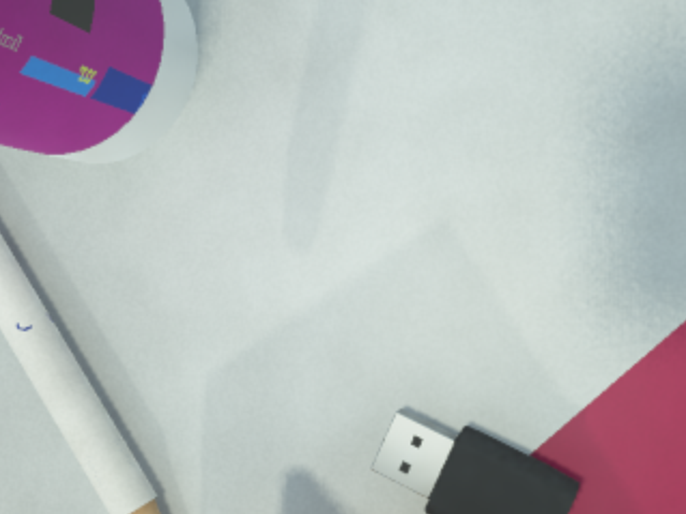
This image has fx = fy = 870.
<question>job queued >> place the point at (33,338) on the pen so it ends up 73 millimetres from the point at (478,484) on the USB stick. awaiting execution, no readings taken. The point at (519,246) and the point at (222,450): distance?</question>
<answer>71 millimetres</answer>
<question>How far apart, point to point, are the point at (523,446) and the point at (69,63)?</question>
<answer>102 millimetres</answer>
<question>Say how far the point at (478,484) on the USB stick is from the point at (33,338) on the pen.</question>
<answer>91 millimetres</answer>
